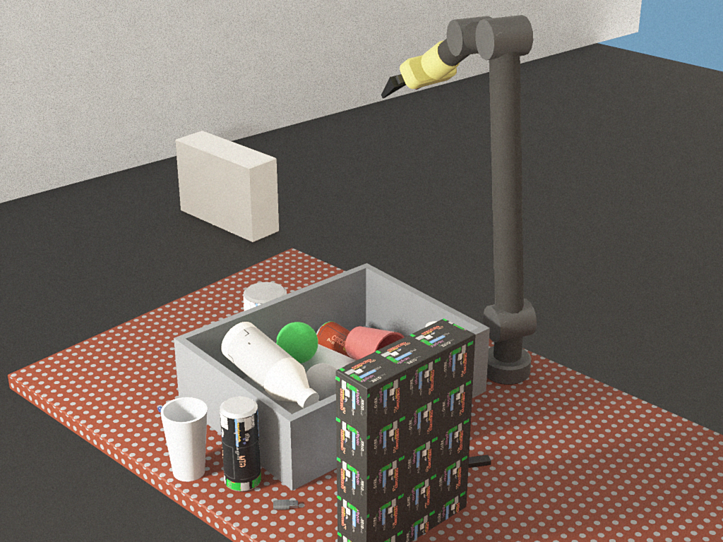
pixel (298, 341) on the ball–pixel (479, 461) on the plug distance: 34 cm
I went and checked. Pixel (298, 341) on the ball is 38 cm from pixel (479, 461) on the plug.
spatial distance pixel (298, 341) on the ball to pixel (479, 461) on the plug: 38 cm
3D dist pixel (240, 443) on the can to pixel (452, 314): 50 cm
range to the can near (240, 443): 181 cm
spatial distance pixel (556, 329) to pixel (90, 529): 177 cm
